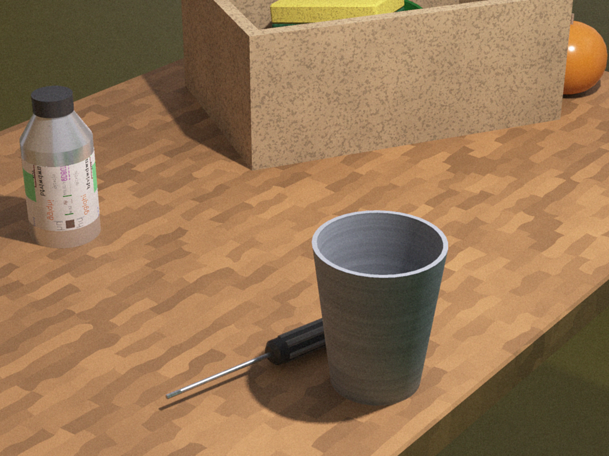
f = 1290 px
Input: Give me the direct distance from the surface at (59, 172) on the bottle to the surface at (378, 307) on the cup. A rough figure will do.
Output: Around 12 inches
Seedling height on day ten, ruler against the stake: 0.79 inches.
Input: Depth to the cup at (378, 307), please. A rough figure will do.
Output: Around 30 inches
